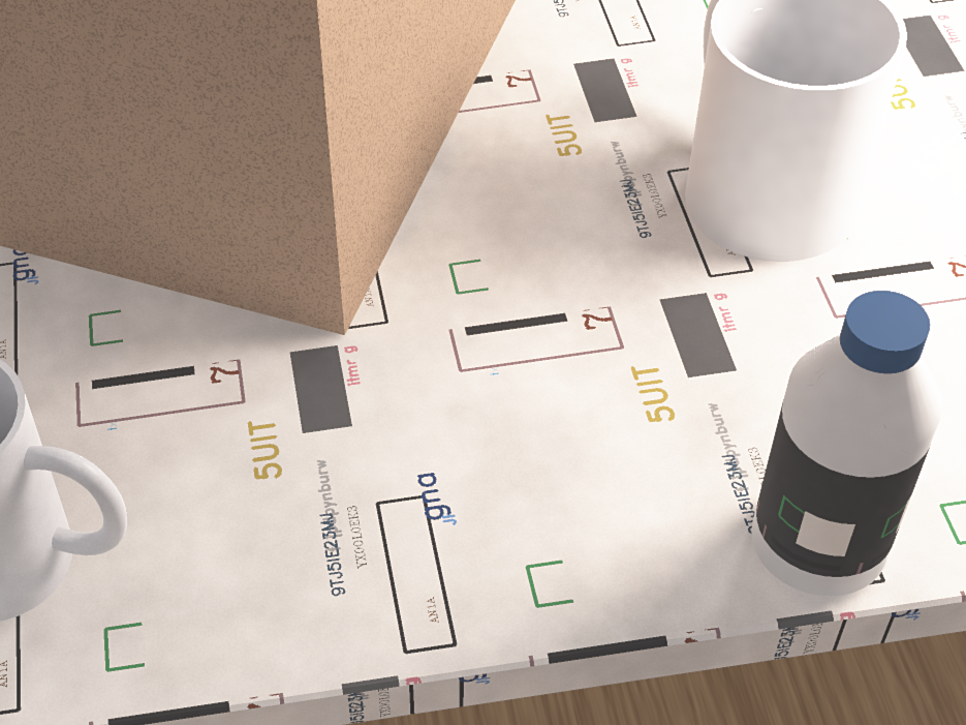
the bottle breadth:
5.6 centimeters.
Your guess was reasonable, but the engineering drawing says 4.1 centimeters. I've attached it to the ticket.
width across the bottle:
4.1 centimeters.
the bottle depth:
43.8 centimeters.
